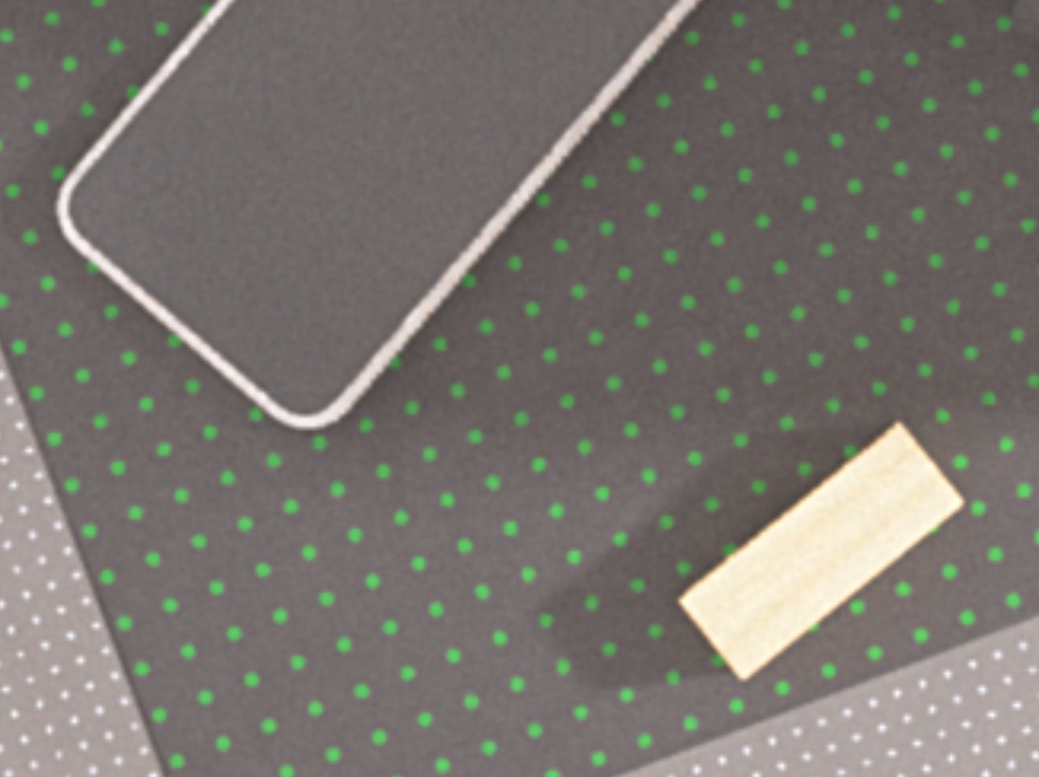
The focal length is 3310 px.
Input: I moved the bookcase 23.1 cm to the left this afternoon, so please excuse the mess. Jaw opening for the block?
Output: around 2 cm
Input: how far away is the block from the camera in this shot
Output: around 65.8 cm
